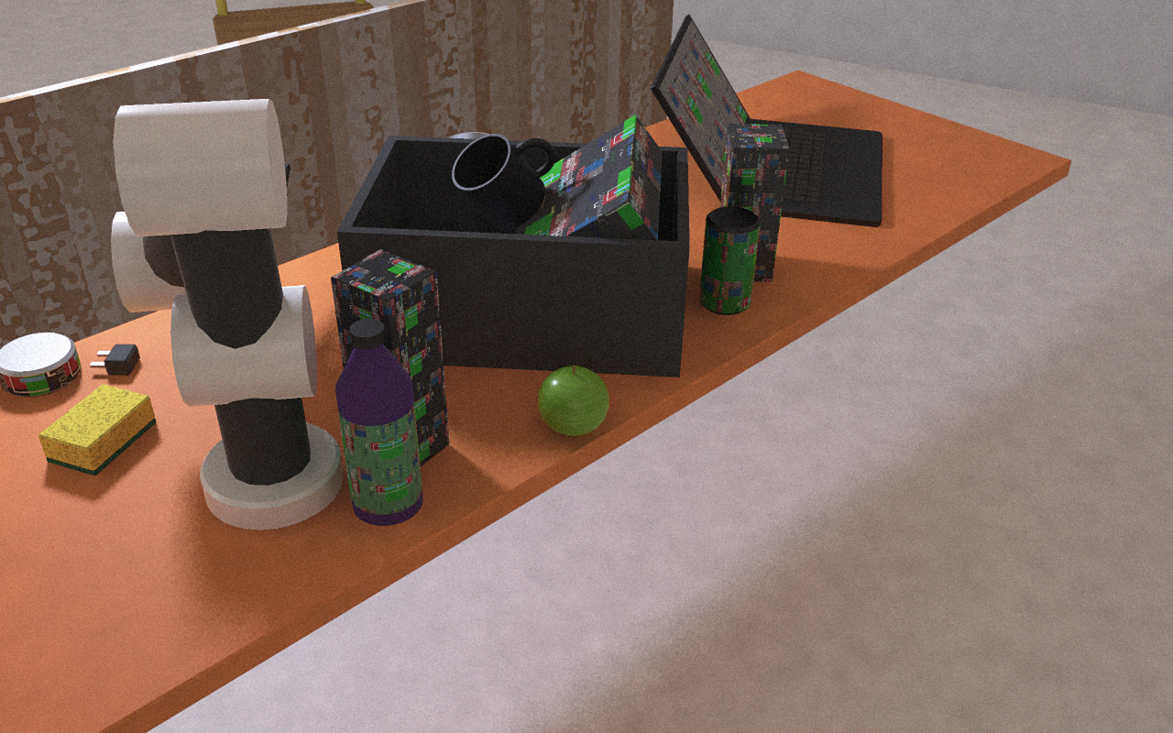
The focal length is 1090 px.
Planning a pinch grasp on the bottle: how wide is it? 6.8 cm or so.
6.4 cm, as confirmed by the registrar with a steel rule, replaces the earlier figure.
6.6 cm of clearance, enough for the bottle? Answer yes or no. yes
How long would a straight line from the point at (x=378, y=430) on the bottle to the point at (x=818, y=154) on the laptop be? I get 95.9 cm.
